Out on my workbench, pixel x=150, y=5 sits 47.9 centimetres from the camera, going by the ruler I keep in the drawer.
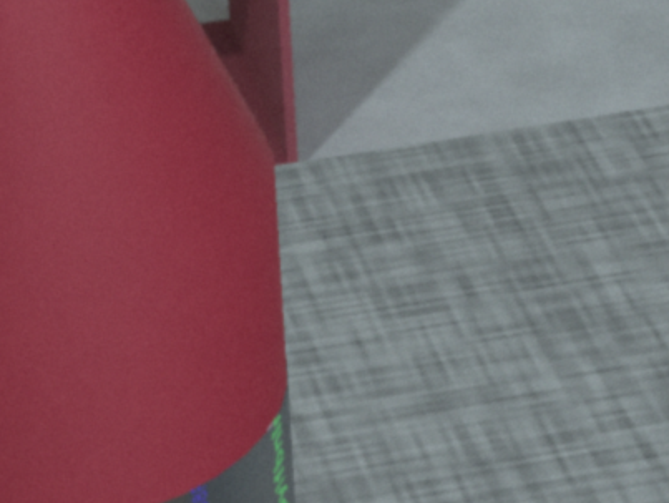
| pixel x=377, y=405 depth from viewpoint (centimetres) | 78.2 |
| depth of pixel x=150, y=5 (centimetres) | 47.9 |
